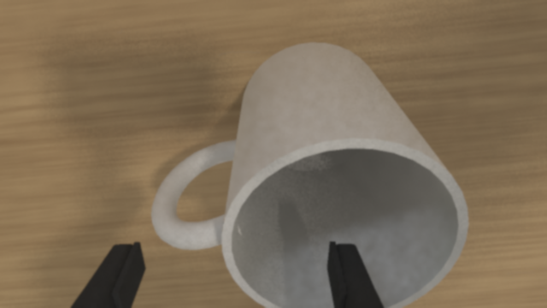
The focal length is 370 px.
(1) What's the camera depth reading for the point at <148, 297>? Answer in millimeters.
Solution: 278
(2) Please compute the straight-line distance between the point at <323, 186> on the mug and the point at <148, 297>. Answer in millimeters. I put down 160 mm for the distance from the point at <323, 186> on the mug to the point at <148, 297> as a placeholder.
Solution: 167
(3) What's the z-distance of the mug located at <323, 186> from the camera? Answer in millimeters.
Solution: 204
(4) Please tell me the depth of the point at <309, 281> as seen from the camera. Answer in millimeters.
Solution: 148
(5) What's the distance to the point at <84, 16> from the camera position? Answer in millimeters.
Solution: 178
